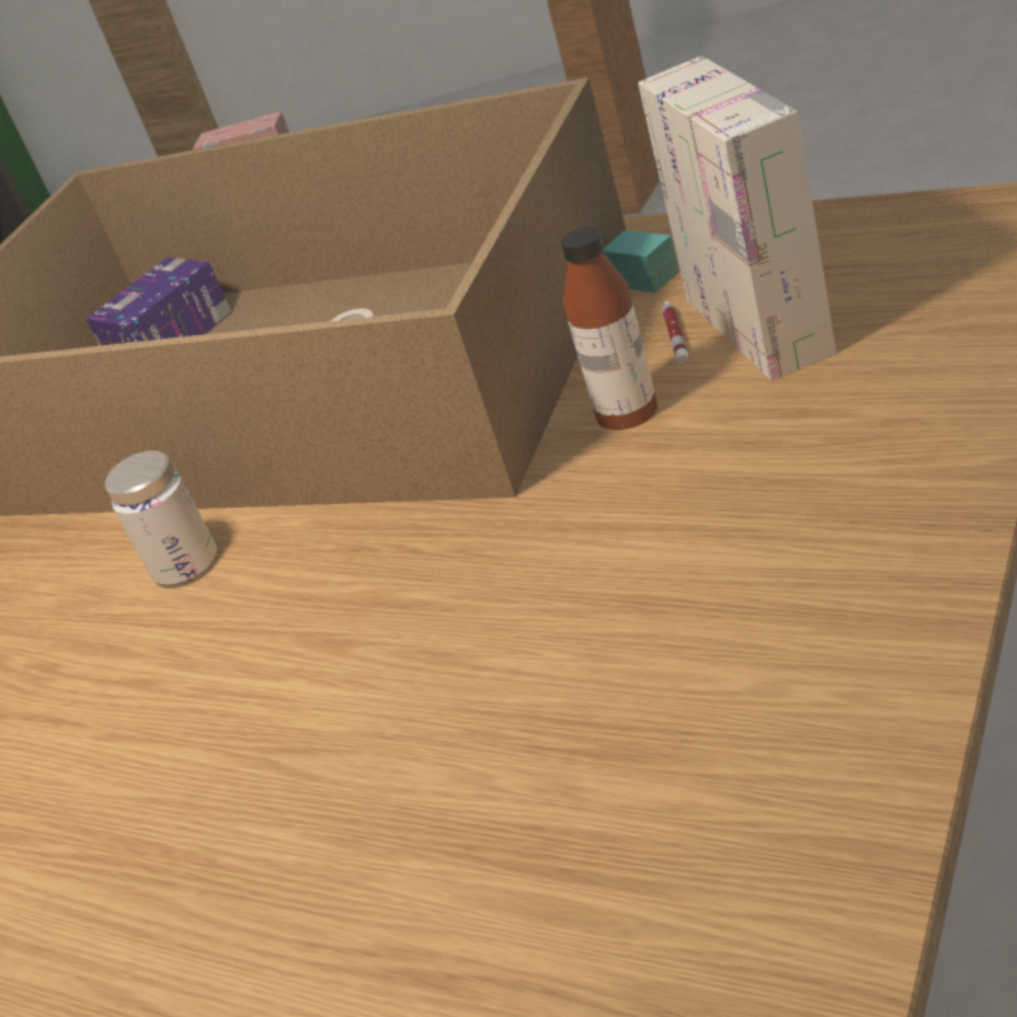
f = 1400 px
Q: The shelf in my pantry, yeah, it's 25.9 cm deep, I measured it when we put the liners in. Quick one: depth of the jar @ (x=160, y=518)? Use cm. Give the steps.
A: Actual span: about 11.2 cm
Edge pixels: (128, 457), (192, 578)
Span in the image = sqrt((192 - 128)^2 + (578 - 457)^2) = 137 px
Distance from the camera = focal length * actual span / span in the image = 1400 * 11.2 / 137 = 114.5 cm
